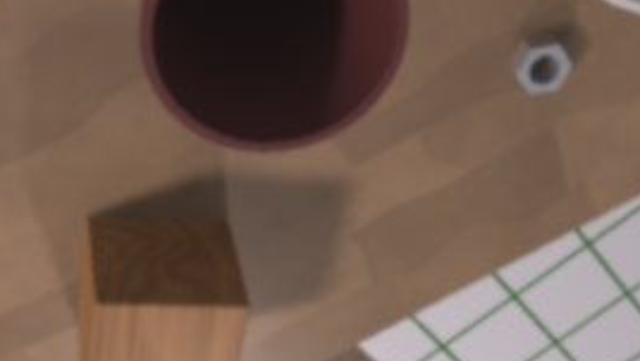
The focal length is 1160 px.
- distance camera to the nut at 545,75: 45.4 cm
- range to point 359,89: 32.2 cm
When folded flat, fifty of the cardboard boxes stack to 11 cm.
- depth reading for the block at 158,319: 41.6 cm
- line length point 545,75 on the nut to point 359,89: 15.4 cm
